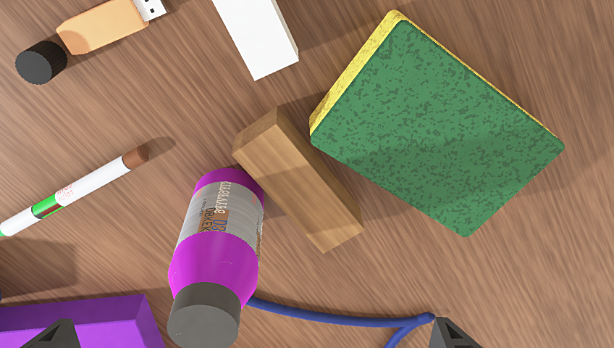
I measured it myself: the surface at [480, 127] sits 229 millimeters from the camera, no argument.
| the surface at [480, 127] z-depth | 229 millimeters. |
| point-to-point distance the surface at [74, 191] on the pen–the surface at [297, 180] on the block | 129 millimeters. |
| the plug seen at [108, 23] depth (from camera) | 217 millimeters. |
